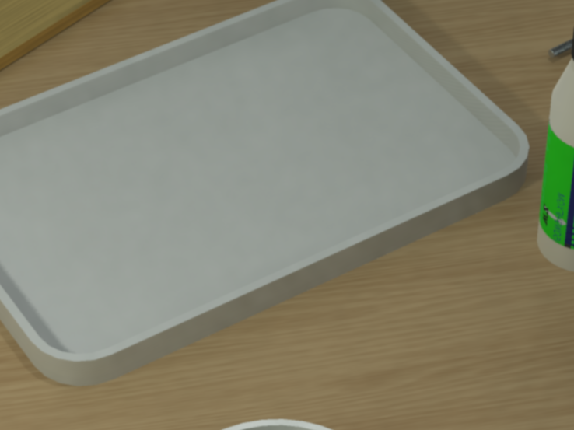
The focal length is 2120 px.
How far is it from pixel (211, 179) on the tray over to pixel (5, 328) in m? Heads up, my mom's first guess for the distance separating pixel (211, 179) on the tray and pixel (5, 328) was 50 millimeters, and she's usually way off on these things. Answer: 0.141
